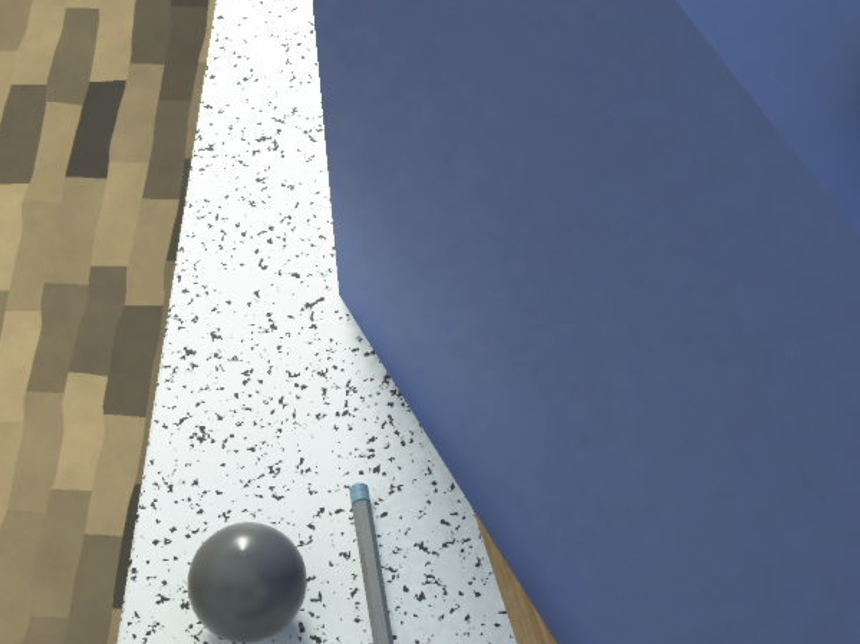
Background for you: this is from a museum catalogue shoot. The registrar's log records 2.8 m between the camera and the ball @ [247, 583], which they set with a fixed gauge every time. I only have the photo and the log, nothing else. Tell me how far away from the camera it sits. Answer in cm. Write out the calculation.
Depth = 280.0 cm (from the question)
Answer: 280.0 cm
